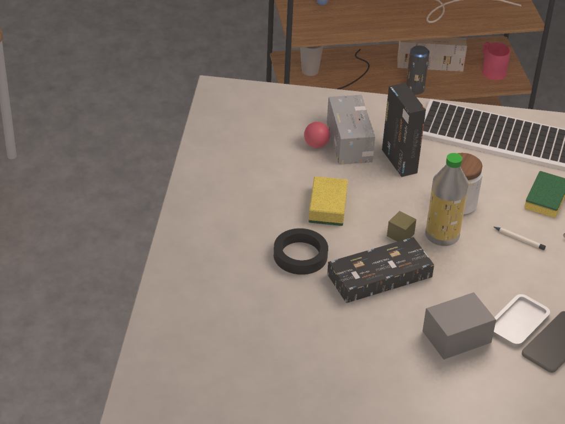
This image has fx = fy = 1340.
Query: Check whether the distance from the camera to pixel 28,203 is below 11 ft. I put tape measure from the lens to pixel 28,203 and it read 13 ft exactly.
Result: No
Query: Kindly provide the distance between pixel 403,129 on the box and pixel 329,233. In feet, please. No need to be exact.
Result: 1 ft
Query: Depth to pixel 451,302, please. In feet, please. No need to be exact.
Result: 8 ft
